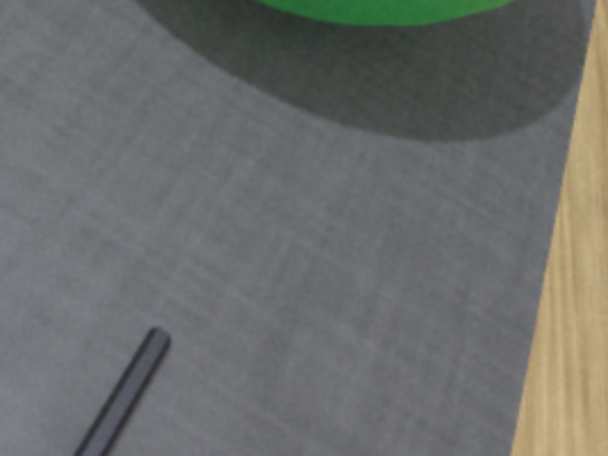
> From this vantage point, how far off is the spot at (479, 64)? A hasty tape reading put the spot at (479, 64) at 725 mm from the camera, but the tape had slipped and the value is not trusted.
283 mm.
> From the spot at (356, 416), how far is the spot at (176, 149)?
83 mm.
